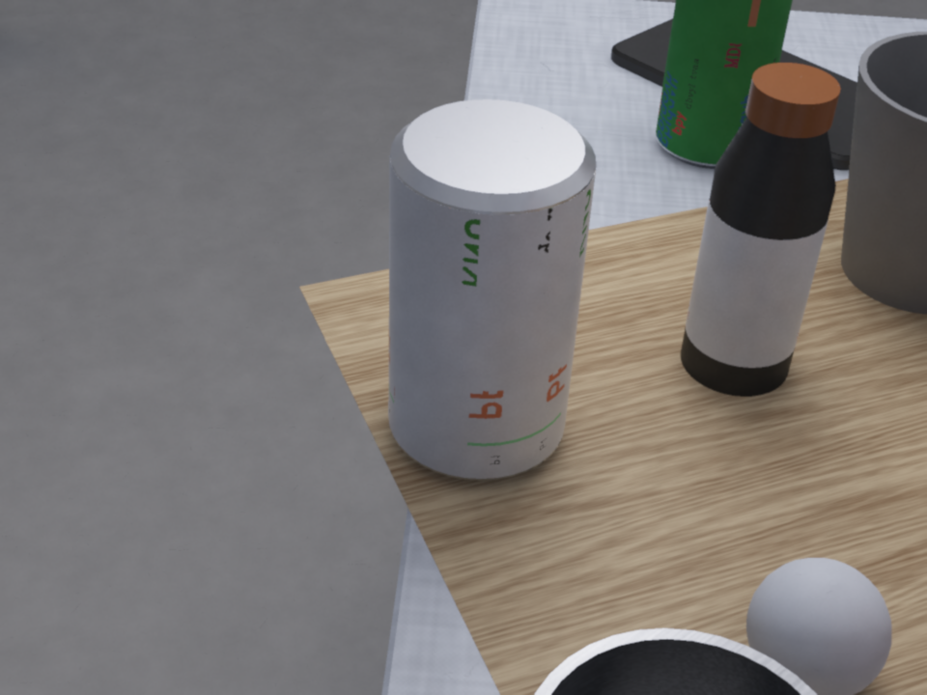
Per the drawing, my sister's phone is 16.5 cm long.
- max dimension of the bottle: 13 cm
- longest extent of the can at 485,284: 13.2 cm
